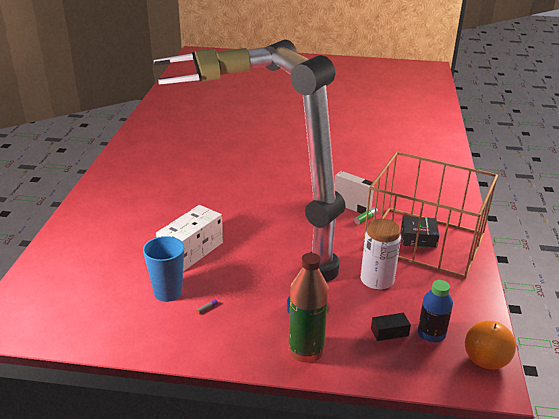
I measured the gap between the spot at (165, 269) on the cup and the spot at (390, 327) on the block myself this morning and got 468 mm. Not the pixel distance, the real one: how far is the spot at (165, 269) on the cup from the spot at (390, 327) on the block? 468 mm.
